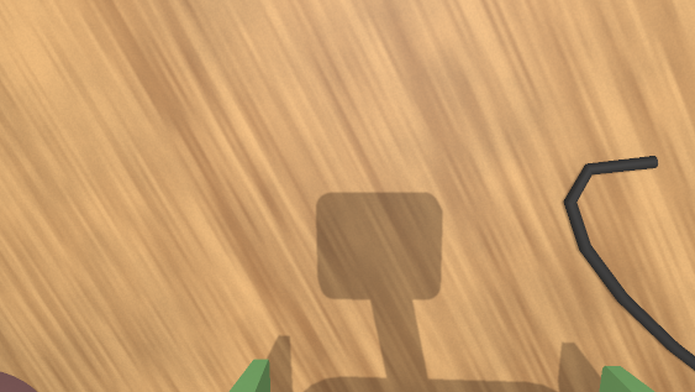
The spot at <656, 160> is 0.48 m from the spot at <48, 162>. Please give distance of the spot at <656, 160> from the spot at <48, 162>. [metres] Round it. 0.48 m
